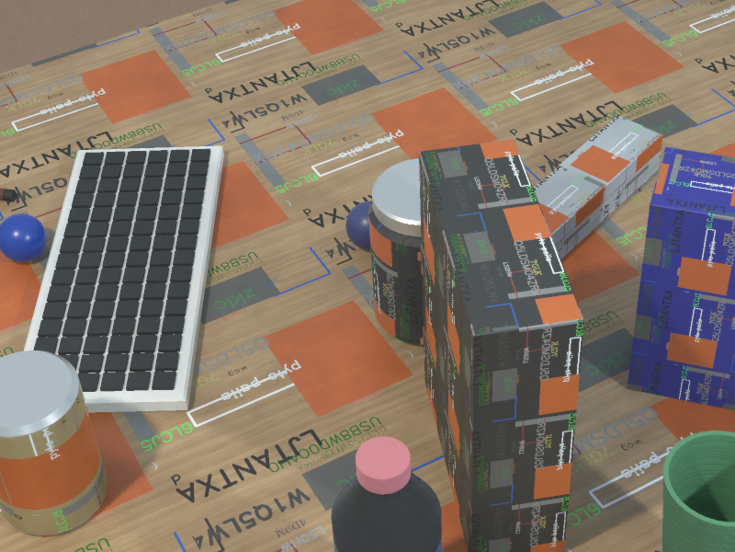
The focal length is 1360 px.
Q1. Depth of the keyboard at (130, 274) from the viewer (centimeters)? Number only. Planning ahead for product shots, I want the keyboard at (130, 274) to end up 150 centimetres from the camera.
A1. 107.9

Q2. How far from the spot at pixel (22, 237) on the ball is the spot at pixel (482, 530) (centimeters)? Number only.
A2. 46.5

